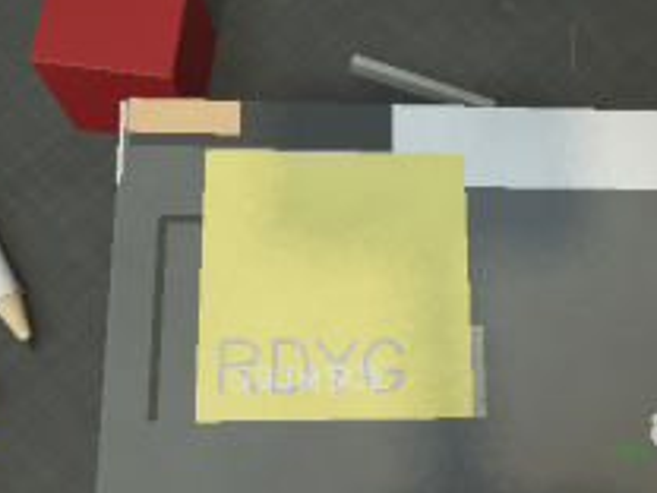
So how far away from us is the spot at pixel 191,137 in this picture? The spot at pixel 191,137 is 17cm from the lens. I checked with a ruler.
17cm
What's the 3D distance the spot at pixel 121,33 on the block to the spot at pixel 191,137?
3cm
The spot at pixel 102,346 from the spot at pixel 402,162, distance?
7cm
